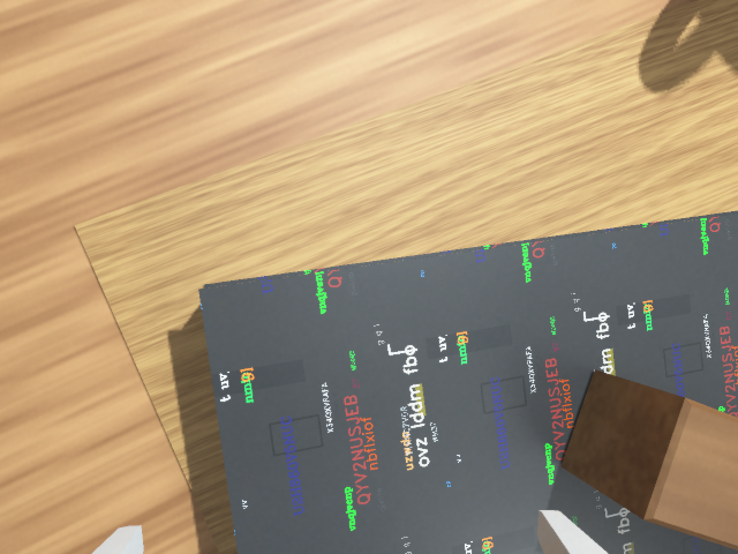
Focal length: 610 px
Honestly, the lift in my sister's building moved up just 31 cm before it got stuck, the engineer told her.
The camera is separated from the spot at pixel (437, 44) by 19.4 cm.
